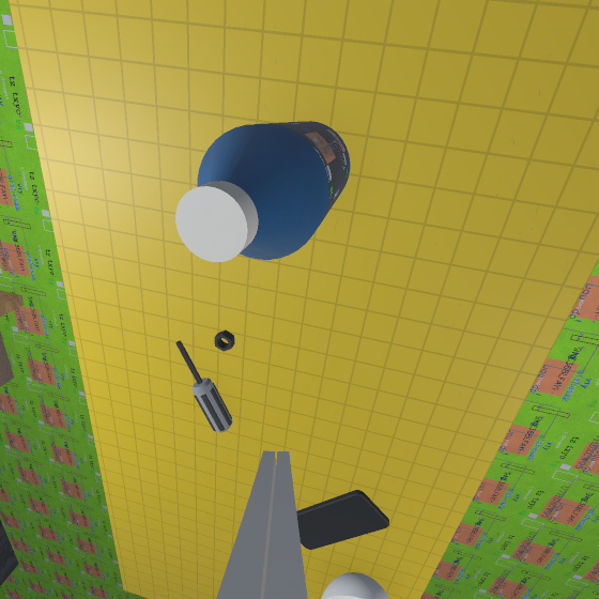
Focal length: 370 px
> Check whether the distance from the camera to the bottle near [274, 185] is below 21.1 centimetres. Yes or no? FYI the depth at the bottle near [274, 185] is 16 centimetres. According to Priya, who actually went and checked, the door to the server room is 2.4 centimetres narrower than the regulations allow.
yes
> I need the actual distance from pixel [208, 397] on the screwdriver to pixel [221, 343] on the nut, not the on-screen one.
The straight-line distance between pixel [208, 397] on the screwdriver and pixel [221, 343] on the nut is 6.6 centimetres.
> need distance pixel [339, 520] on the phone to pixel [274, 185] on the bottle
A string stretched from pixel [339, 520] on the phone to pixel [274, 185] on the bottle would measure 46.4 centimetres.
